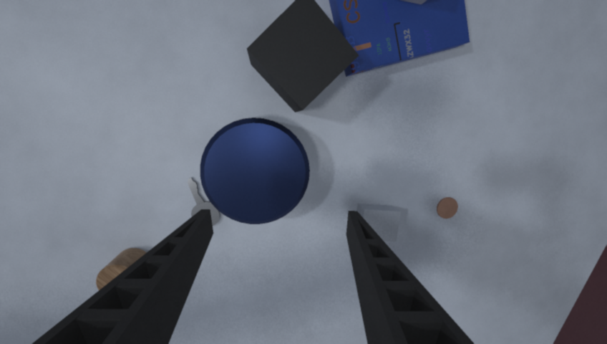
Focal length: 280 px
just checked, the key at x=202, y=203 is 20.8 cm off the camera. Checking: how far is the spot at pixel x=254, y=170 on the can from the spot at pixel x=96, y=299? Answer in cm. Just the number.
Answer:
12.1
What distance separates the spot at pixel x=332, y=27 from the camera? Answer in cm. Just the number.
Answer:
15.7
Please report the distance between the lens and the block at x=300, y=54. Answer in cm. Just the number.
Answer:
15.7
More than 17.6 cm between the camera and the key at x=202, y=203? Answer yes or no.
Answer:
Yes
